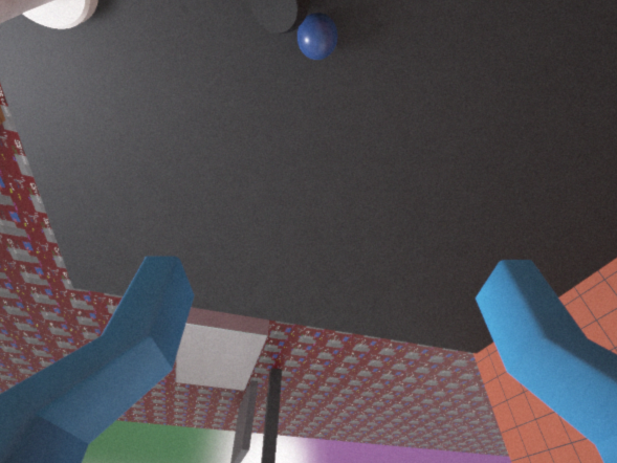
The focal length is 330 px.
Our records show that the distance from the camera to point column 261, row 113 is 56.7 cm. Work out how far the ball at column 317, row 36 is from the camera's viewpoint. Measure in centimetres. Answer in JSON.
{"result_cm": 43.6}

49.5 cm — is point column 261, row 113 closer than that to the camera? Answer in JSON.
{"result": false}

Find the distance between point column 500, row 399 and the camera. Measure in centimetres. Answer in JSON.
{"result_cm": 103.8}

